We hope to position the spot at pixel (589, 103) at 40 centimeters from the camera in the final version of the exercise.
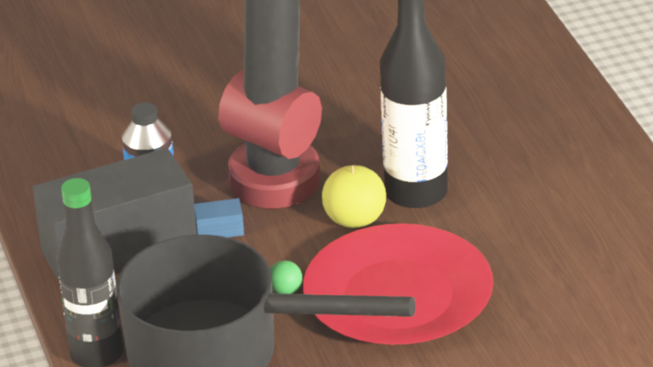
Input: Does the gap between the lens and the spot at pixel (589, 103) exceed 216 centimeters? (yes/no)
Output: Yes
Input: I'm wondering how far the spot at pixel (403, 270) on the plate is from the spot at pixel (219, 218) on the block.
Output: Estimated: 23 centimeters.
